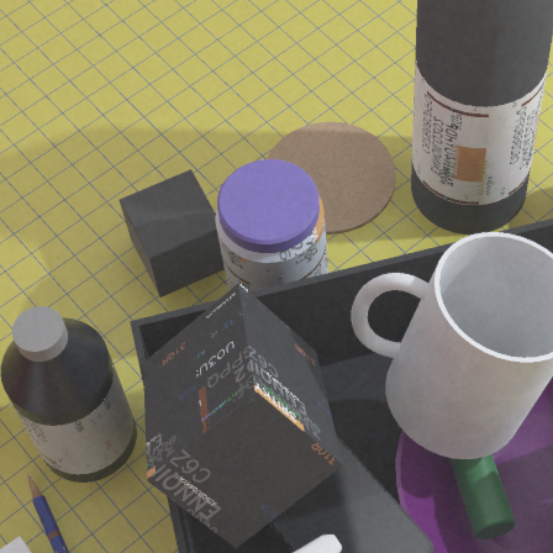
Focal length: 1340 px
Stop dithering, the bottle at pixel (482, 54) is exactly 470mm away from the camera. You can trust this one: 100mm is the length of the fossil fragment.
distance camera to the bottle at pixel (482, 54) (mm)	470
